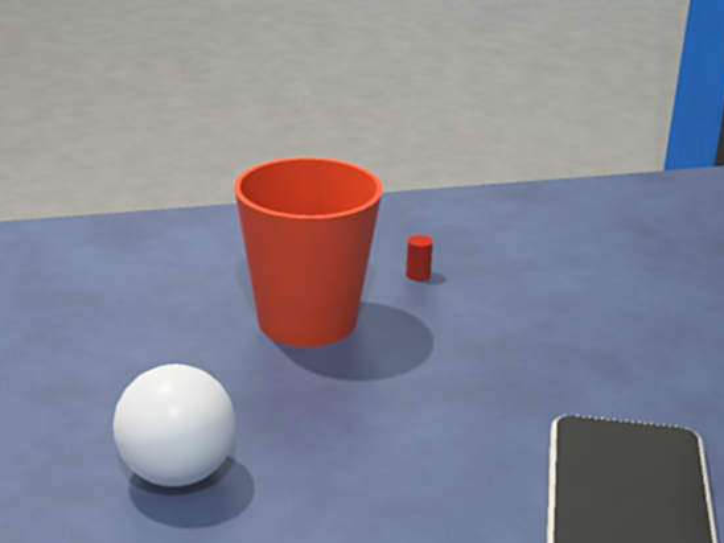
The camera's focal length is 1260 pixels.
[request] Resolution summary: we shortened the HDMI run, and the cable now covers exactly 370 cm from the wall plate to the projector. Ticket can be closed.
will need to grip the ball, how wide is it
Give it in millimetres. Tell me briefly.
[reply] Around 55 mm, I'd say.
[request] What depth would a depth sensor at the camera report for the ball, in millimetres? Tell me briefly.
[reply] Roughly 568 mm from the viewpoint.
